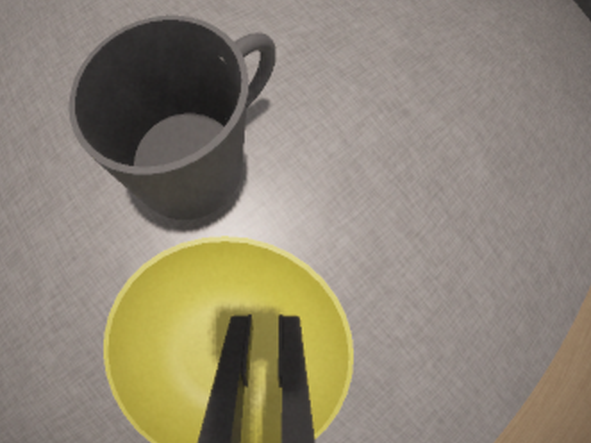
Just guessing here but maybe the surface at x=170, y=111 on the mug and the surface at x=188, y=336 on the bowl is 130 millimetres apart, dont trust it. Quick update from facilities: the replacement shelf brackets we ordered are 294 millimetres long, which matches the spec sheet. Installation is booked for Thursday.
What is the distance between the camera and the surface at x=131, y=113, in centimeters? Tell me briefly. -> About 18.4 centimetres from the camera.
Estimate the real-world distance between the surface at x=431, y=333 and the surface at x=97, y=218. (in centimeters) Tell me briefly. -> Looks like 25.9 centimetres.
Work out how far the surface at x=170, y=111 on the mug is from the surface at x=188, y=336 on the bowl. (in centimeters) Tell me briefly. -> Around 15.5 centimetres, point to point.
